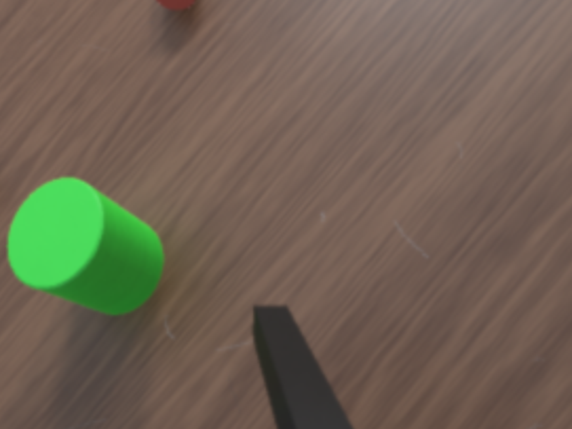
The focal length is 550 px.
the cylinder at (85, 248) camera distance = 14.9 cm
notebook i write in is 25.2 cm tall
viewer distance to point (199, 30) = 21.8 cm
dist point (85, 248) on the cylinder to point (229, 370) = 5.8 cm
